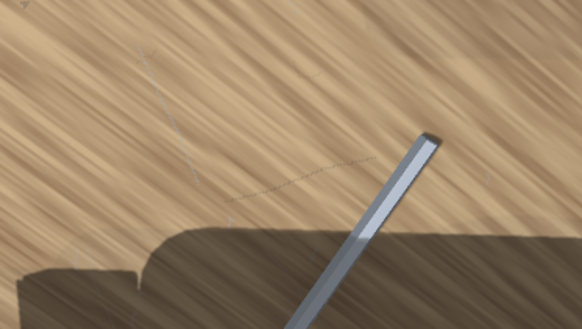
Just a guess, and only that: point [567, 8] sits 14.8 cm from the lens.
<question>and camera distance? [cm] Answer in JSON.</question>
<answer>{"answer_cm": 11.7}</answer>
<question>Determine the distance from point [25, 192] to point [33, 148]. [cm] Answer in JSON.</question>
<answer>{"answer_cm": 0.7}</answer>
